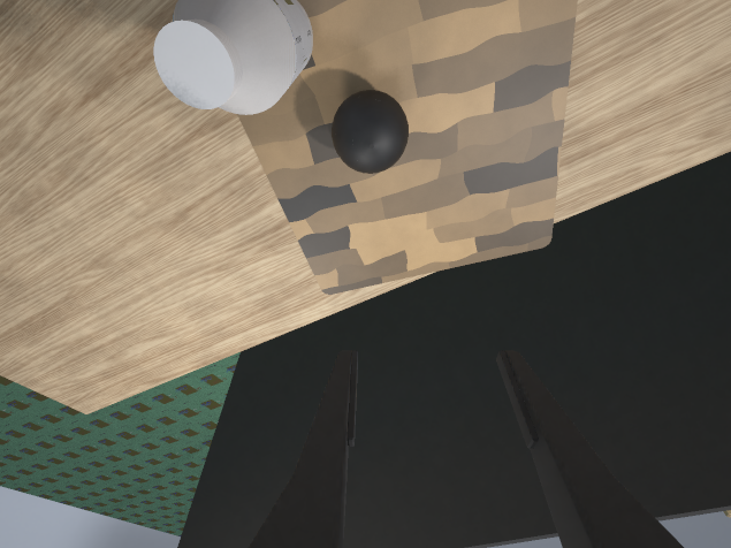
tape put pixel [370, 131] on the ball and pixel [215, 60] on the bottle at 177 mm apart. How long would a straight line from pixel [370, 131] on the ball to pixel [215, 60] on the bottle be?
177 mm
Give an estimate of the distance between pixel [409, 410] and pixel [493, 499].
249 mm
